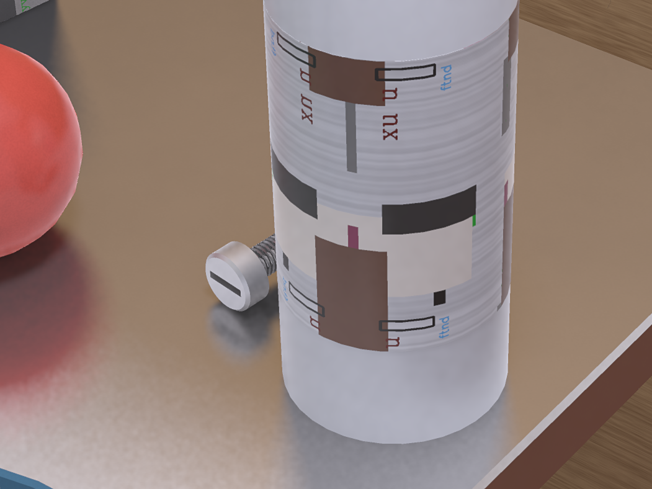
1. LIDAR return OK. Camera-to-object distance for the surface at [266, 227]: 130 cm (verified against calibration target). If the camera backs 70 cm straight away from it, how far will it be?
Going by the figure you gave, it's 200 cm.
